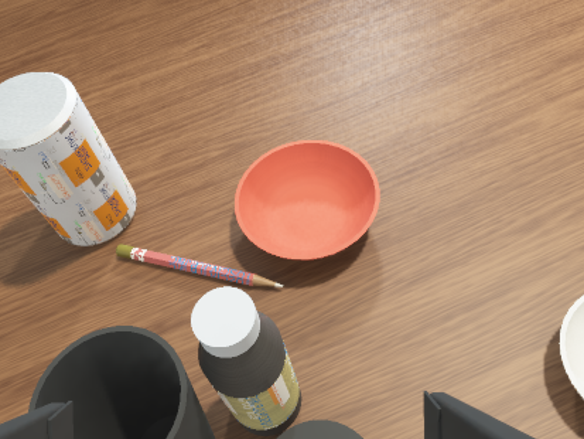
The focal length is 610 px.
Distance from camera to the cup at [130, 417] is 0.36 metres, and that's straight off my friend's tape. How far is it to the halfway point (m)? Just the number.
0.18
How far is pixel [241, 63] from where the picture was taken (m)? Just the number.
0.559
